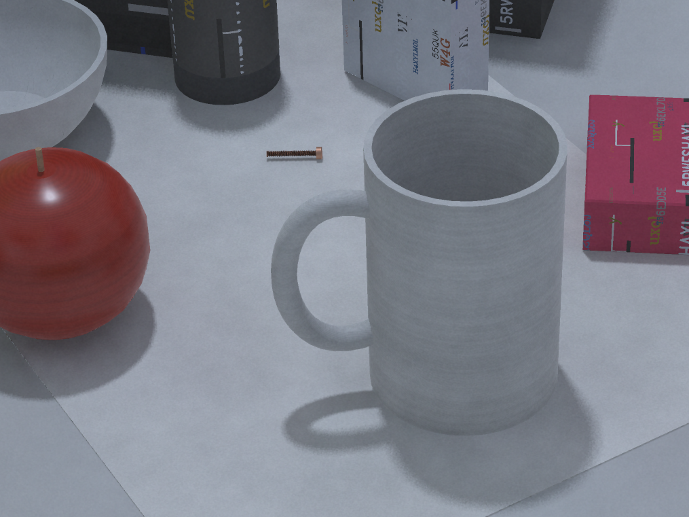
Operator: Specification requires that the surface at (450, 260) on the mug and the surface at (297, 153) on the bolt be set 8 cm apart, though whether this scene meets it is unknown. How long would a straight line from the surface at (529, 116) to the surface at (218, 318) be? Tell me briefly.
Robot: 16.2 cm
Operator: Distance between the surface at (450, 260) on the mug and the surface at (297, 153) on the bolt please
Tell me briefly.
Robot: ~20.9 cm
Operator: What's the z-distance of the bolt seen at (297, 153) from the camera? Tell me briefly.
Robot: 96.4 cm from the camera.
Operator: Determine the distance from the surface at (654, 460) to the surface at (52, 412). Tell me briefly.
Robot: Around 23.2 cm.
